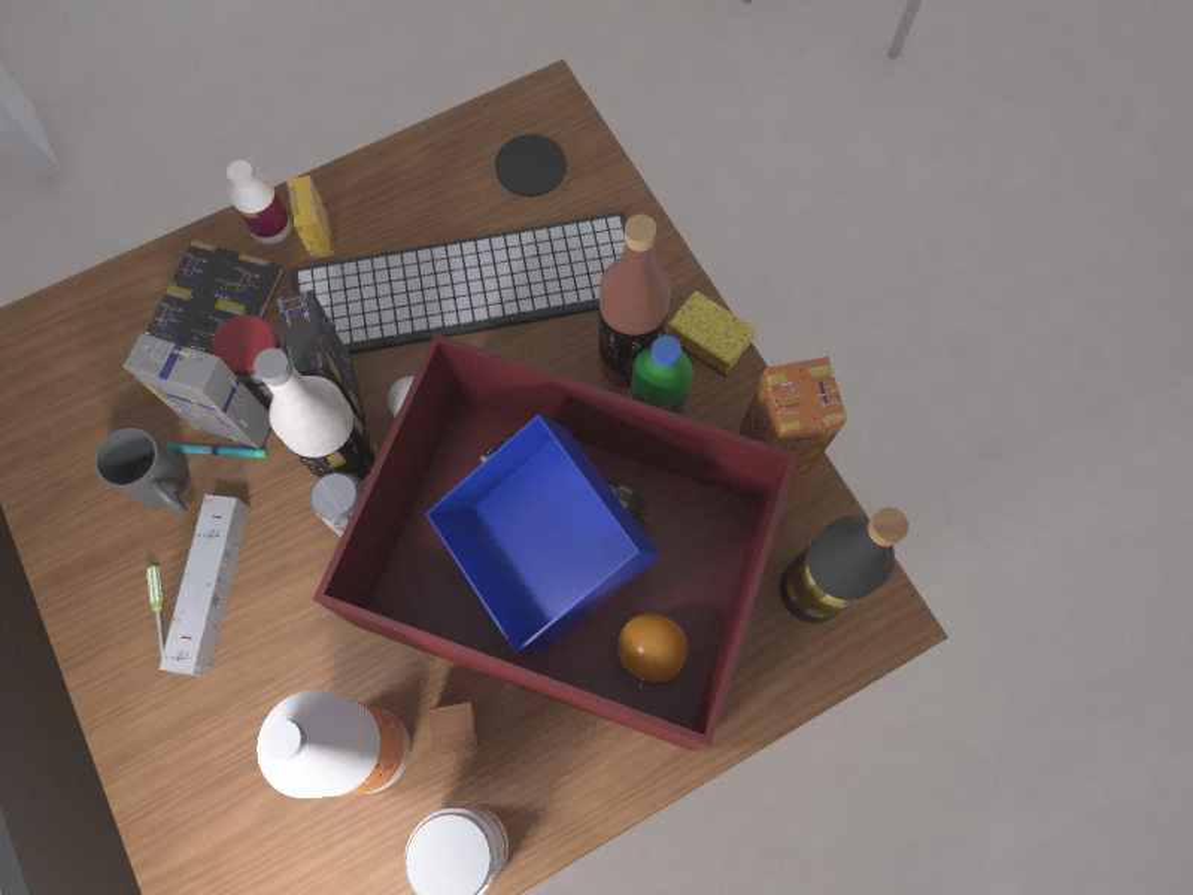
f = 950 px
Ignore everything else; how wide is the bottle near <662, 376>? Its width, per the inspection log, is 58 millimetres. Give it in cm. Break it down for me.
True size = 5.8 cm (as stated)
There's nothing to calculate: the width is 5.8 cm.
